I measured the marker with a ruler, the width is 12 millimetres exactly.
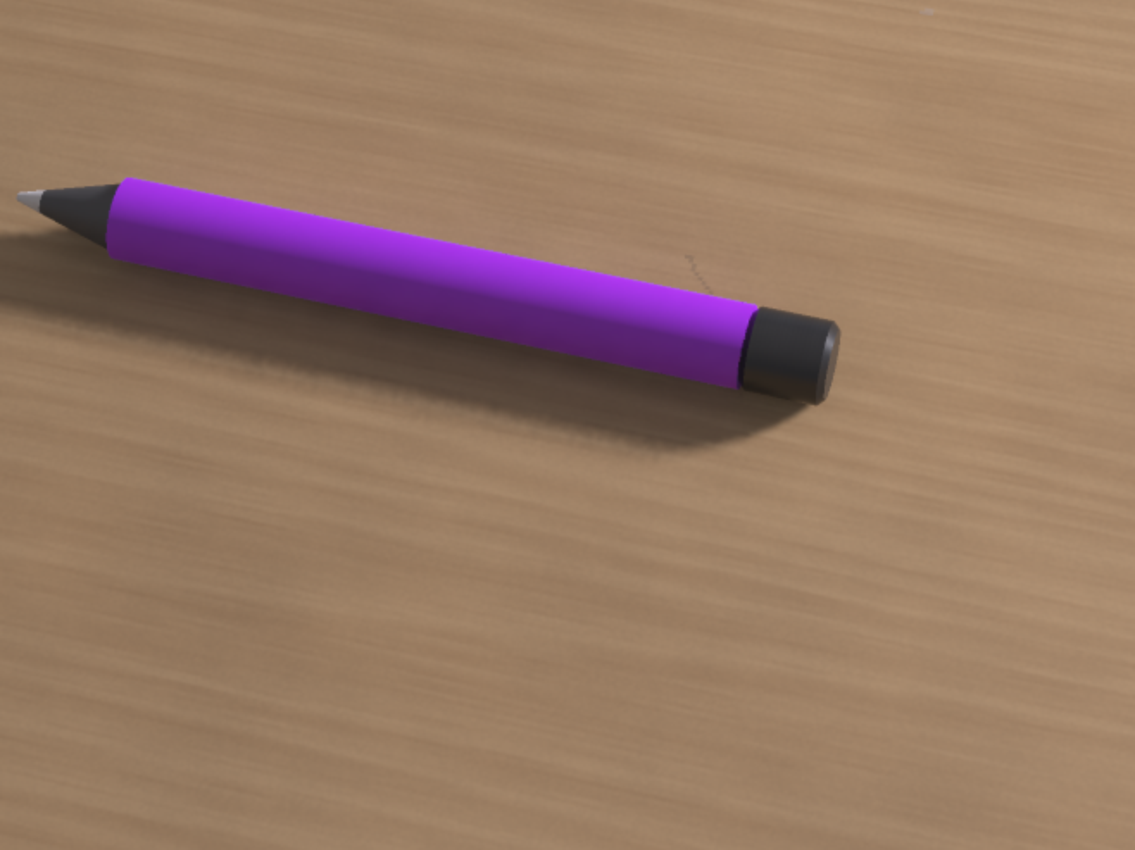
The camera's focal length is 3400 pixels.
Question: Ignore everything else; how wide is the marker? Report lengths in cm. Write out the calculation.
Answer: Real span ~ 1.2 cm (as stated)
Answer: 1.2 cm
